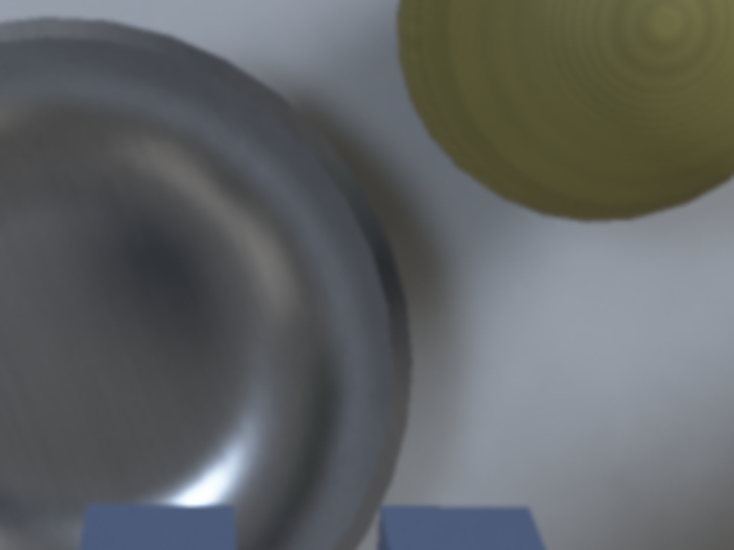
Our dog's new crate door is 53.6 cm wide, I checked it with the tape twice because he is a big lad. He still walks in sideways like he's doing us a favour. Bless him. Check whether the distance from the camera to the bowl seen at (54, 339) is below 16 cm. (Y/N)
N
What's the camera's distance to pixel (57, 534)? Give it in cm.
The camera is 21.6 cm from pixel (57, 534).
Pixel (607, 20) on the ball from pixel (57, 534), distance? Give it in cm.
Roughly 12.6 cm.
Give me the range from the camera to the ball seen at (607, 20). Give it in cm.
15.8 cm.
